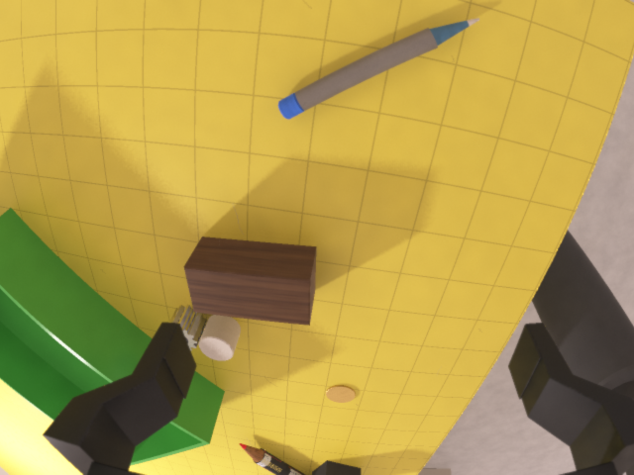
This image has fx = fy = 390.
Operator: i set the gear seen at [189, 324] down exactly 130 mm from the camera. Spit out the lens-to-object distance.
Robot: 130 mm.
